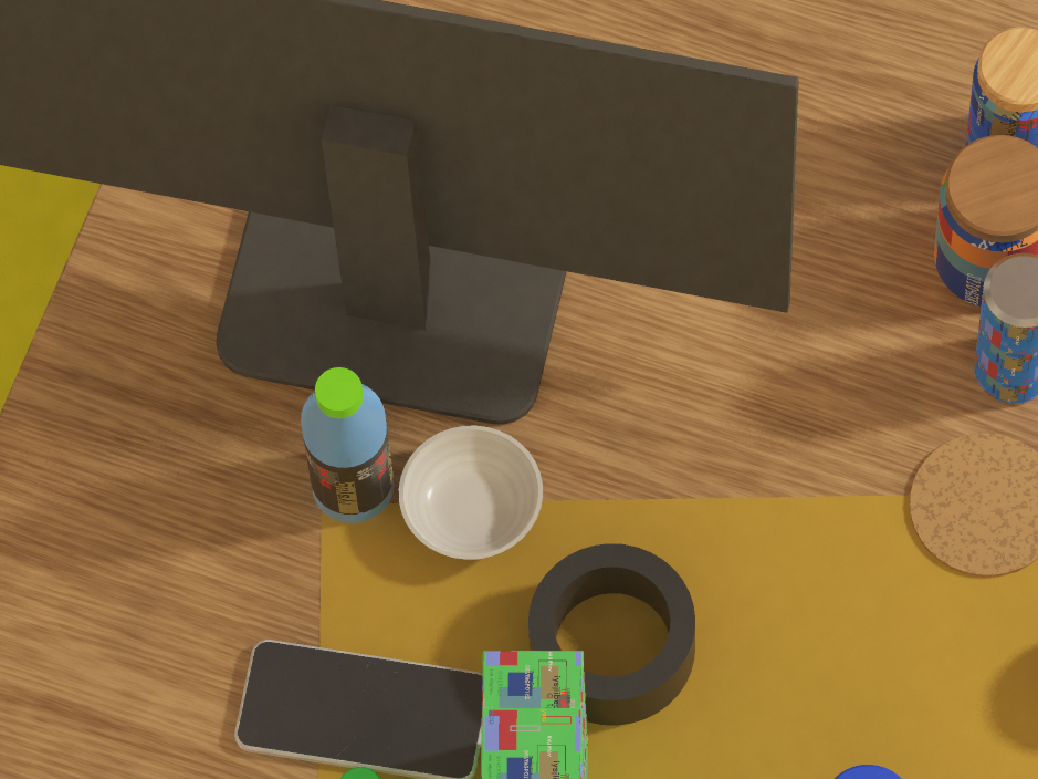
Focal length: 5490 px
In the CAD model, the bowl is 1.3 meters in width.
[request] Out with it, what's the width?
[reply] I think there's been a mix-up: it looks like 0.09 meters, not 1.3 meters.
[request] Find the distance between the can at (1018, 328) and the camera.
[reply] 3.56 meters
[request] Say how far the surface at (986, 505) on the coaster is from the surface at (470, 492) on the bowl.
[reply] 0.34 meters
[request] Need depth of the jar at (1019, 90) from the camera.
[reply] 3.61 meters
